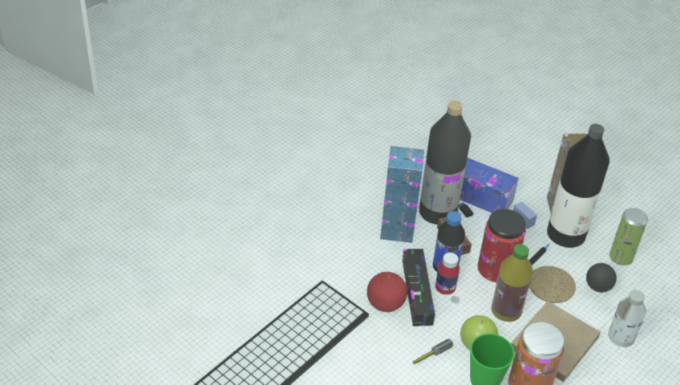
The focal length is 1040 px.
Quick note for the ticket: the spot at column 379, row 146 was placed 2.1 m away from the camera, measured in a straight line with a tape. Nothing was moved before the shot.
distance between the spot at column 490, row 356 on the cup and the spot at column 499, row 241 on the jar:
0.2 m
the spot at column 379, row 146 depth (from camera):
2.1 m
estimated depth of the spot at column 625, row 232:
1.8 m
